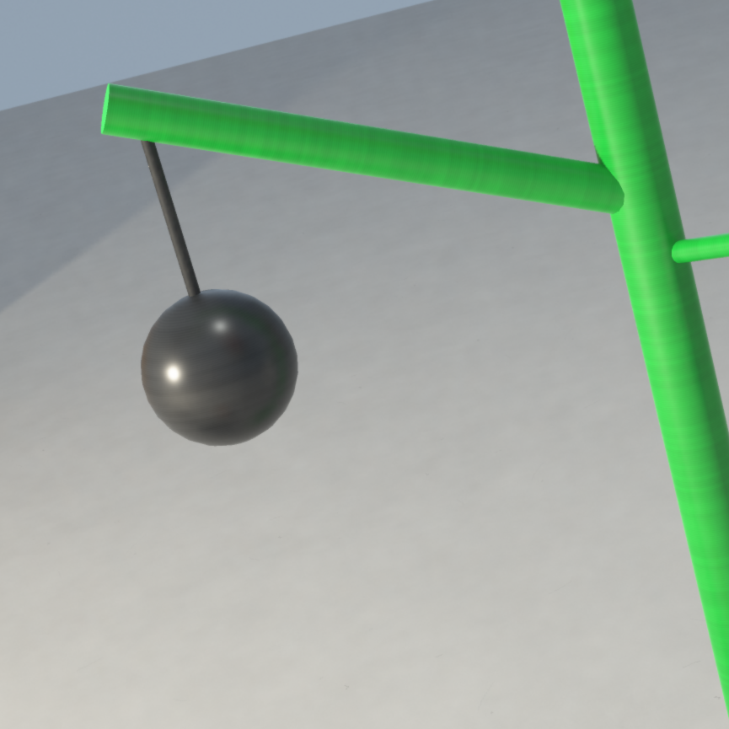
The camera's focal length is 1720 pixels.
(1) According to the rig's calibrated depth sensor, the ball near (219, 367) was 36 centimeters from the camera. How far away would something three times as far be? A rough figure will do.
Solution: 108 centimeters
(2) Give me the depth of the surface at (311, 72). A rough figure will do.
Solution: ~307 centimeters
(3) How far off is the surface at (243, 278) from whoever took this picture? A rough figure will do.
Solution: ~164 centimeters
